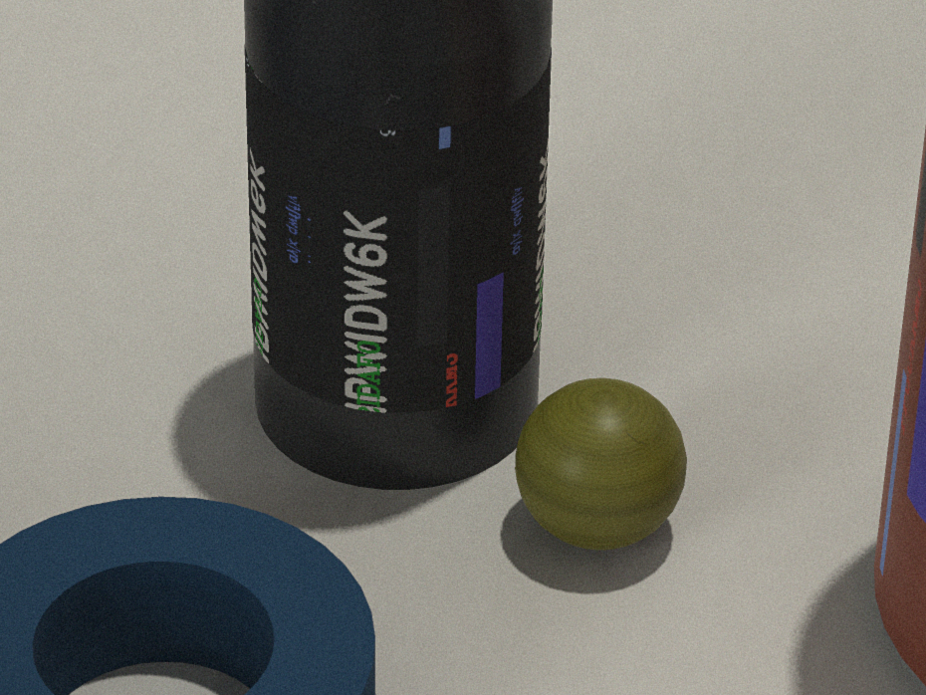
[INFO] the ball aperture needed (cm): 2.5
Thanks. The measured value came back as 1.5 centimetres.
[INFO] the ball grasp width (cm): 1.5
